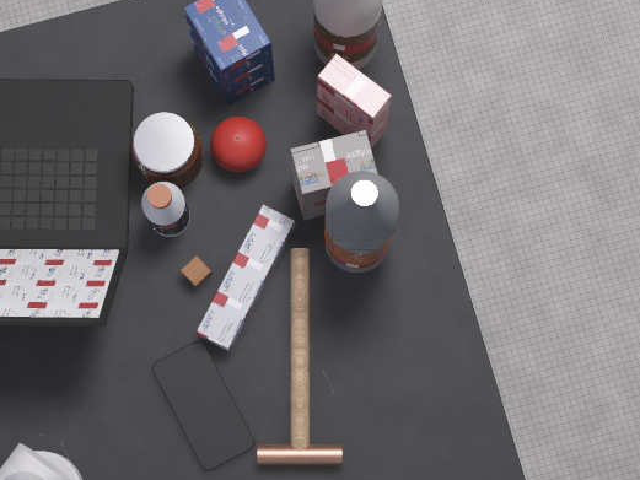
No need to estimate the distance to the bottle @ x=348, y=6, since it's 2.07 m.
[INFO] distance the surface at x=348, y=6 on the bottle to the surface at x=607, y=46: 1.31 m
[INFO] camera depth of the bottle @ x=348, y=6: 2.07 m
